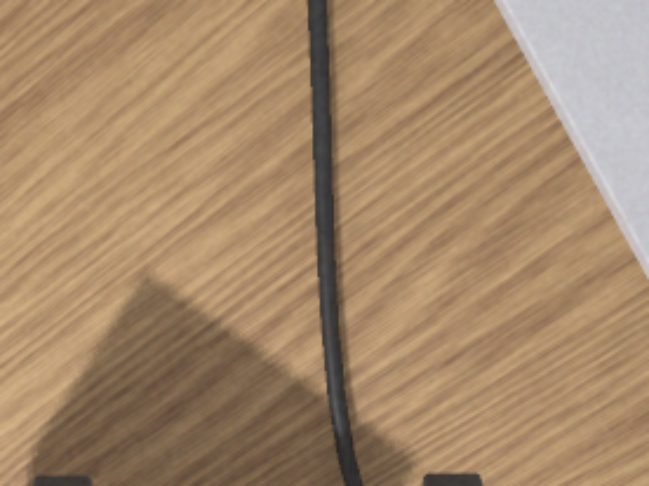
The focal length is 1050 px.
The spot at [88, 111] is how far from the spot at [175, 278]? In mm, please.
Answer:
55 millimetres.
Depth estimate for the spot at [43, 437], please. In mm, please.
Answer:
324 millimetres.
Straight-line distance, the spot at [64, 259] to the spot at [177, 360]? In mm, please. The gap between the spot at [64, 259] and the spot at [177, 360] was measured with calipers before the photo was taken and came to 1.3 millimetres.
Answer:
Roughly 45 millimetres. The 1.3 millimetres figure must have the wrong number or unit.
